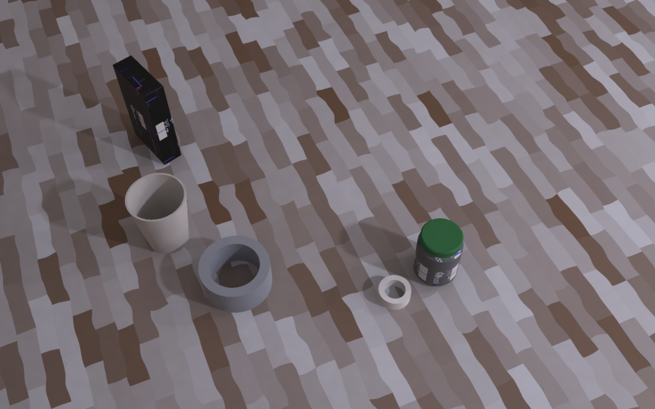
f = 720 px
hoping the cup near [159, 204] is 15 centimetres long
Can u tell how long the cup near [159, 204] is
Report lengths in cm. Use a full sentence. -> The true length of the cup near [159, 204], not its pixel size, is 12.4 centimetres.
